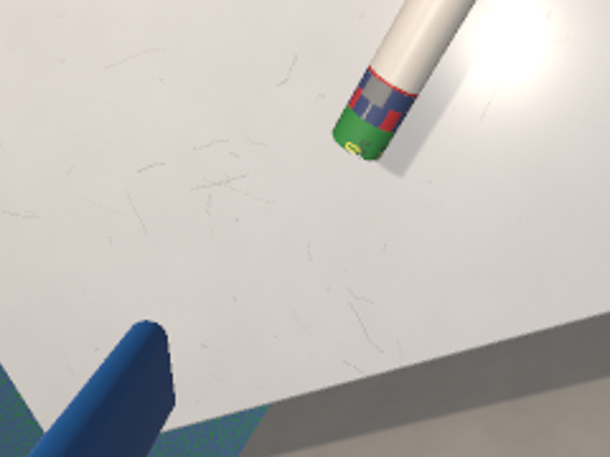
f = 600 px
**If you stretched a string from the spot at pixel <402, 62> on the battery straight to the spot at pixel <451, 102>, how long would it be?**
roughly 31 millimetres

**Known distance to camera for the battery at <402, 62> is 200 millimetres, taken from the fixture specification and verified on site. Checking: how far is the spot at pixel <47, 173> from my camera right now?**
roughly 300 millimetres

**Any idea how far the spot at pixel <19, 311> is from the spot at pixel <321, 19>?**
roughly 222 millimetres

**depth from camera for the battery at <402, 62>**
200 millimetres

